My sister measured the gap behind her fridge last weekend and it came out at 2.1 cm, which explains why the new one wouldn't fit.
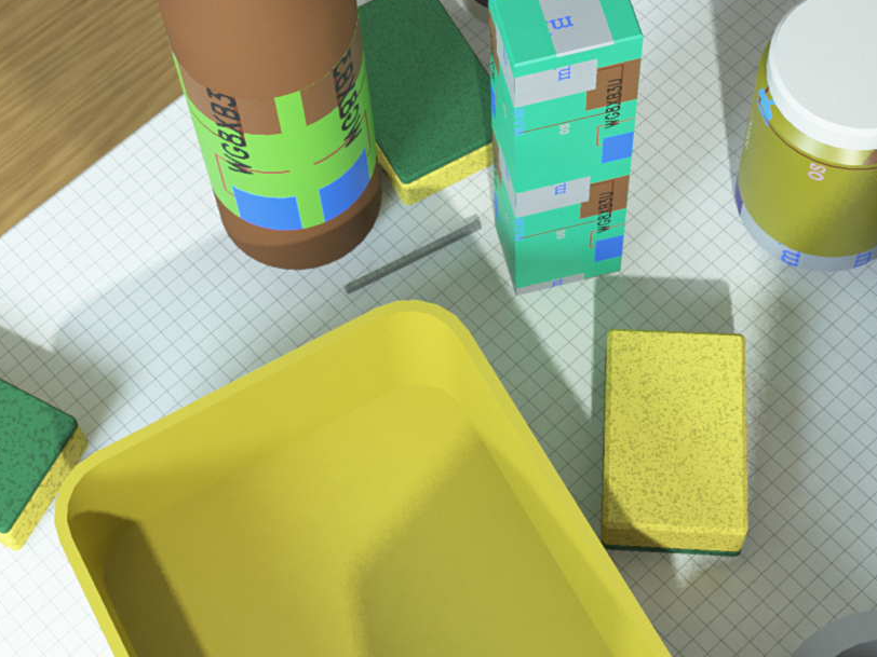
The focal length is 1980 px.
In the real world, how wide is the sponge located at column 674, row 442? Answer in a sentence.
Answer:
That'd be about 5.8 cm.
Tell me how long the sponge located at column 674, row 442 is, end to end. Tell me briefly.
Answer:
9.2 cm, roughly.
